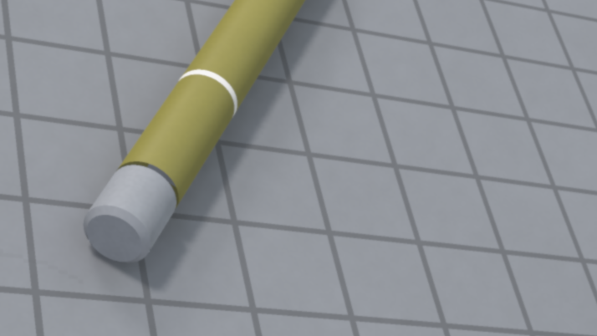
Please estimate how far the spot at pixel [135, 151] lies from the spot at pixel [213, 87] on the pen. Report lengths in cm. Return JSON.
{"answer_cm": 2}

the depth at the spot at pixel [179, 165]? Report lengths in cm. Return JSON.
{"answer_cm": 23}

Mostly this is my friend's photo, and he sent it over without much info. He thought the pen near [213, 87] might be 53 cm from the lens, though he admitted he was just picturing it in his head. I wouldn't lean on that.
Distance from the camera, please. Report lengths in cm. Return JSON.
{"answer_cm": 25}

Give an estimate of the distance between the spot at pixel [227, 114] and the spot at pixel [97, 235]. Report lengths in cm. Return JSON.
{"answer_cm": 4}

